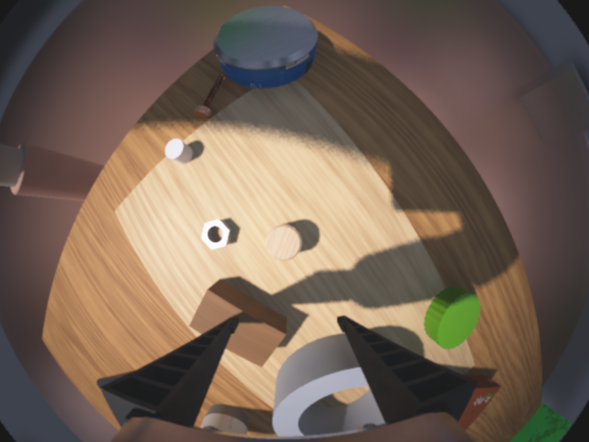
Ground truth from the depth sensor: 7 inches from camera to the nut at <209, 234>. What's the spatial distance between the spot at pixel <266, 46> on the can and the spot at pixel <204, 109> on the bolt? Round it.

around 3 inches

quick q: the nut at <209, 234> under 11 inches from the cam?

yes

